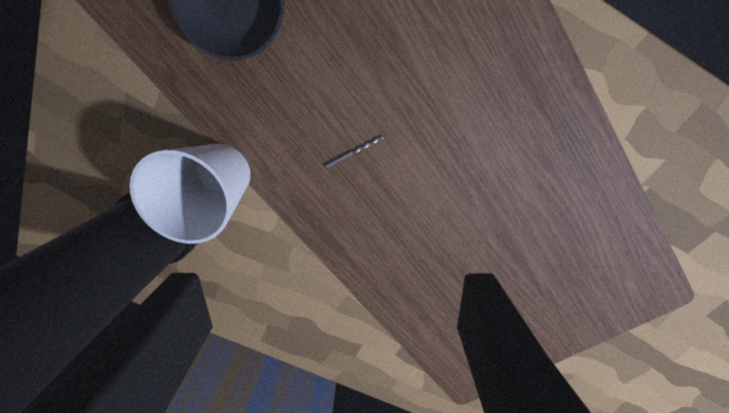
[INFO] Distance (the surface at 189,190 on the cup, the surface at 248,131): 8.5 cm
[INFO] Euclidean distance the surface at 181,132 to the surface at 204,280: 18.2 cm
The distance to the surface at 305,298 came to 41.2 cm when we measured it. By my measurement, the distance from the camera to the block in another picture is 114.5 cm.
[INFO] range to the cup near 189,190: 33.4 cm
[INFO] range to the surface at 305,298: 41.2 cm
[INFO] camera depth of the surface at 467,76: 30.5 cm
